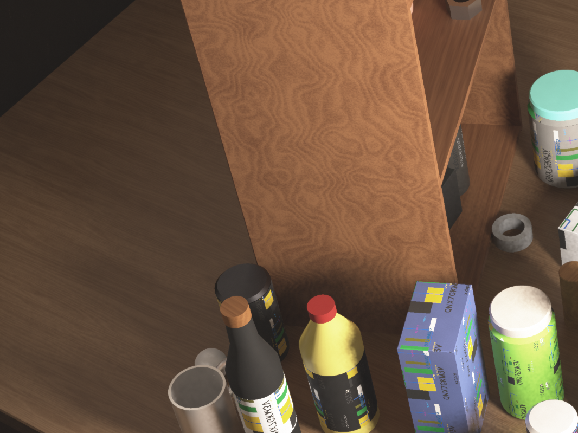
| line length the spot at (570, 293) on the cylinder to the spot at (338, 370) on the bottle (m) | 0.29 |
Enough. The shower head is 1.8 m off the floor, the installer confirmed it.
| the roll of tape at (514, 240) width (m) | 0.05 |
